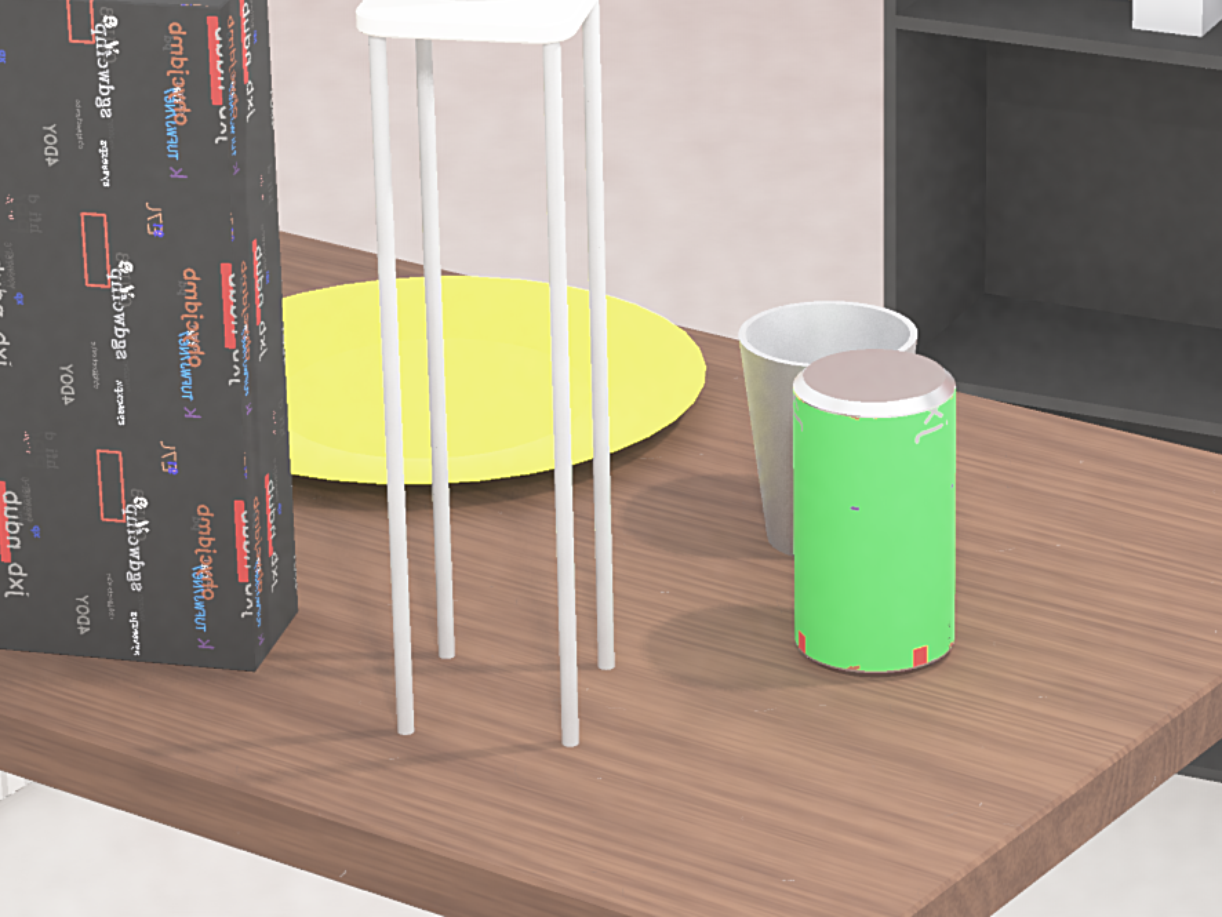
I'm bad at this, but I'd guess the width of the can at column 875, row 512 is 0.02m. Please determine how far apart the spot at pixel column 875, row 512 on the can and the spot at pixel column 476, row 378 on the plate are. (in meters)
~0.38m
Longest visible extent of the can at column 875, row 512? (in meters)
~0.13m
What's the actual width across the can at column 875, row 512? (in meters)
~0.07m
